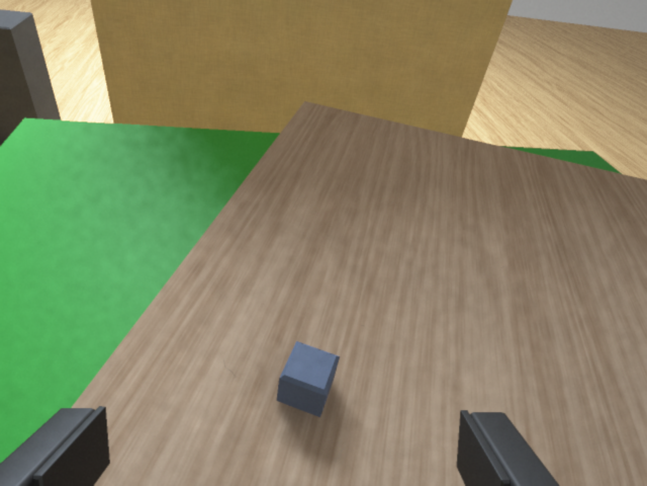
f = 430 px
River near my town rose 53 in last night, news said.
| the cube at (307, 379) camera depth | 6.5 in |
